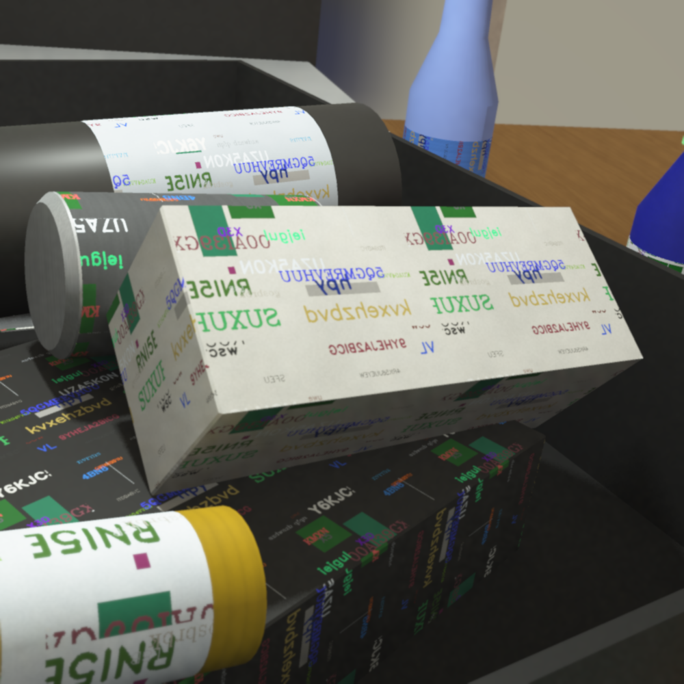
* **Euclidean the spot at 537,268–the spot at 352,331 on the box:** 10 centimetres.
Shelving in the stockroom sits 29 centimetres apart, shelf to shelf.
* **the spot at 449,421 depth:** 35 centimetres.
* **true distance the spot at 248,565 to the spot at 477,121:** 43 centimetres.
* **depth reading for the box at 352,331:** 29 centimetres.
